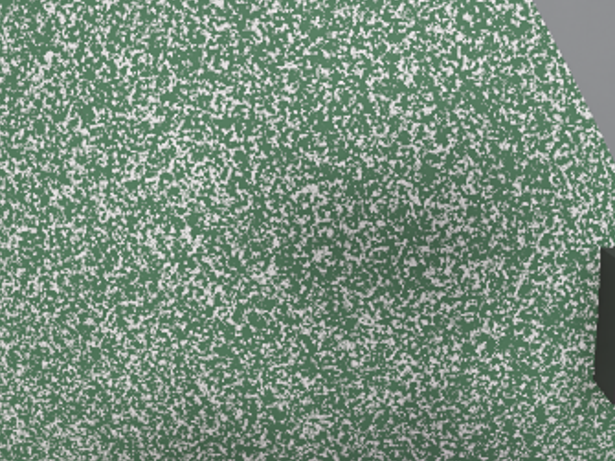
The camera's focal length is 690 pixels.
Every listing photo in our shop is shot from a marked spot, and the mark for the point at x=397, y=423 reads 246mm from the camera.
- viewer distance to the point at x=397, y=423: 246mm
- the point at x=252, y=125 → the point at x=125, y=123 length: 44mm
